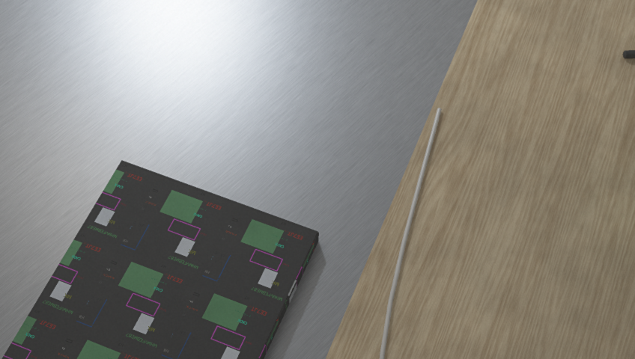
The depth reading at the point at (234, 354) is 75.6 cm.
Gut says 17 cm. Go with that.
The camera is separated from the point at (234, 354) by 75.6 cm.
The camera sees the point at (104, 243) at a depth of 80 cm.
